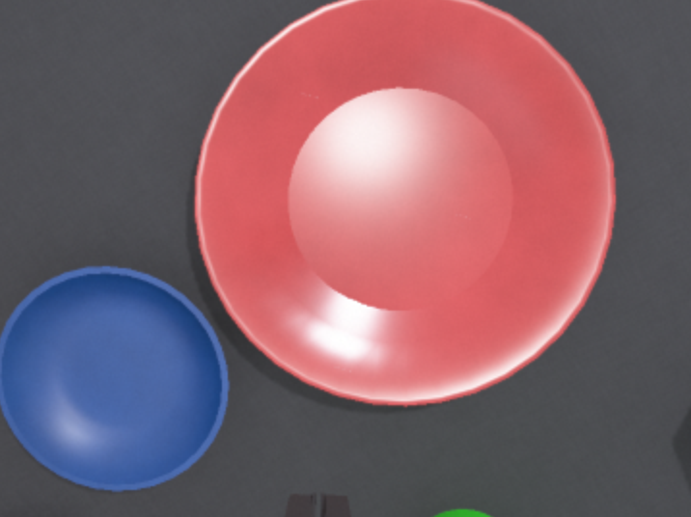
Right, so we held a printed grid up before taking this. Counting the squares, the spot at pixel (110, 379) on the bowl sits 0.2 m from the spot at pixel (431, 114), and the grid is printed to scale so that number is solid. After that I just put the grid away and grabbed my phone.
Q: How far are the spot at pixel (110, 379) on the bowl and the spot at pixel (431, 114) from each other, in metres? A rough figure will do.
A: 0.2 m
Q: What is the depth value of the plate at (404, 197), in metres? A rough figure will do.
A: about 0.35 m
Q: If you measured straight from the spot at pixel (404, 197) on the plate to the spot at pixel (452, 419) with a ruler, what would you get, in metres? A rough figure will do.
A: about 0.11 m
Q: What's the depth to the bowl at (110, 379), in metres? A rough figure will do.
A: about 0.37 m
